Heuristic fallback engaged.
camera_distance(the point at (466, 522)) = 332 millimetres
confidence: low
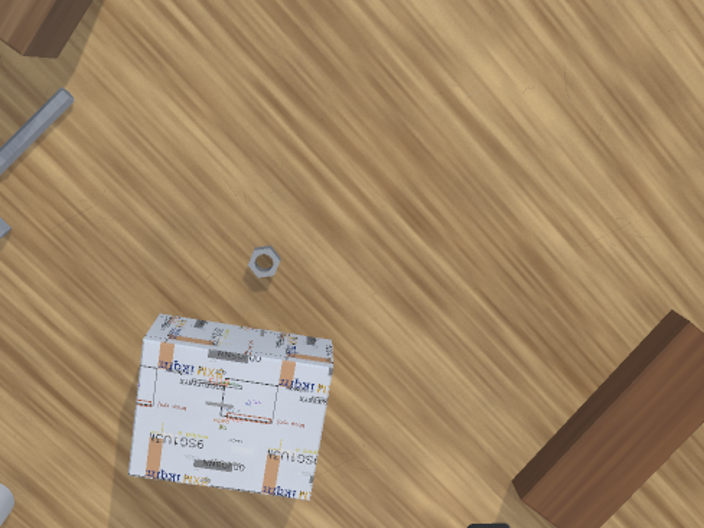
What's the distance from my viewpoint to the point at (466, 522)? Maybe 400 millimetres.
